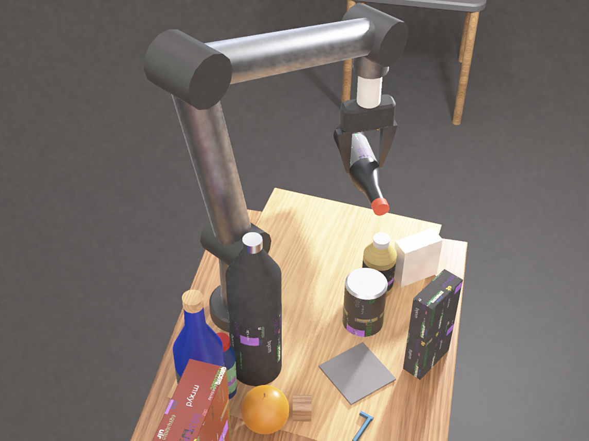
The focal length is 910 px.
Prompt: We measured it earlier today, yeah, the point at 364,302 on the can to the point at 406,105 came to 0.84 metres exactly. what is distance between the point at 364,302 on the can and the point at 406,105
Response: 0.84 metres.

